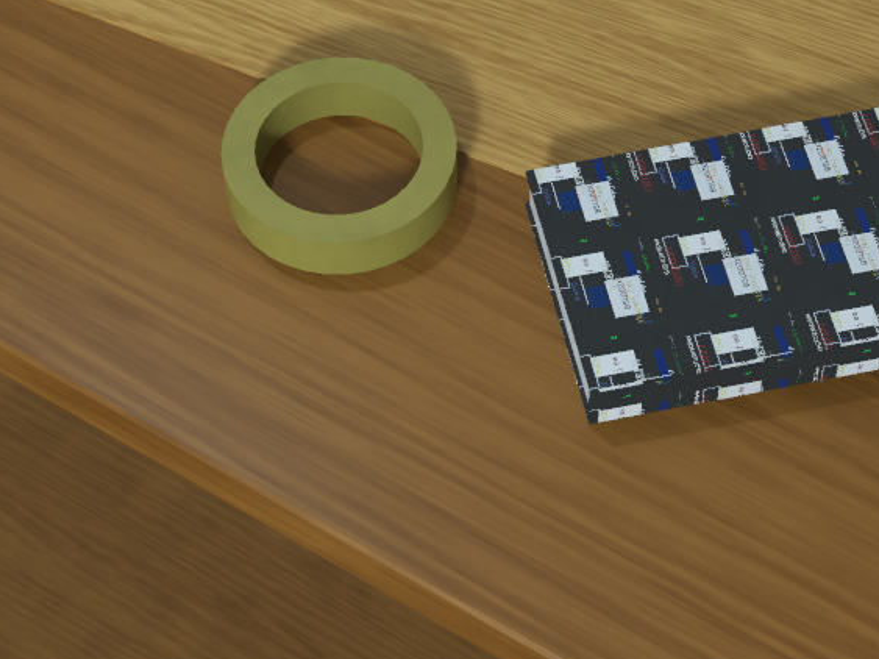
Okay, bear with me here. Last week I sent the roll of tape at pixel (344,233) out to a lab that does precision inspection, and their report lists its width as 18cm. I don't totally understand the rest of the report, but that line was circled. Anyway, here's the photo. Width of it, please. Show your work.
Real size = 18.0 cm (given)
No estimate is needed, so the answer is 18.0 cm.
